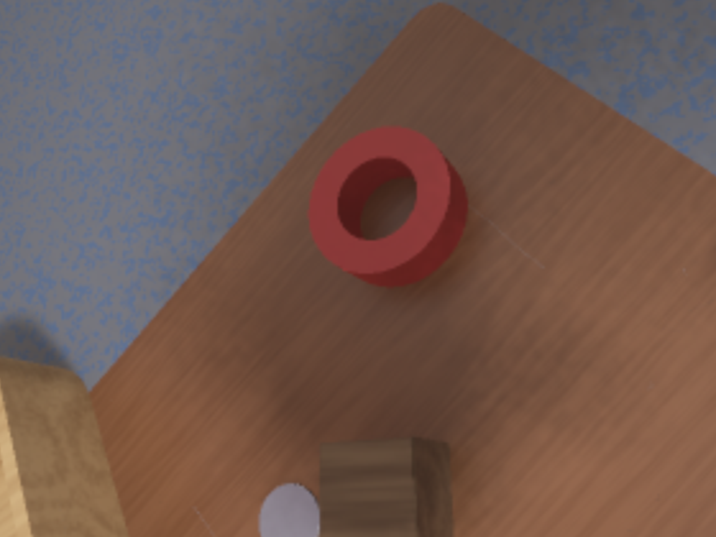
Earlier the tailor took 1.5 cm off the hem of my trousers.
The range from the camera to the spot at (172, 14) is 36 cm.
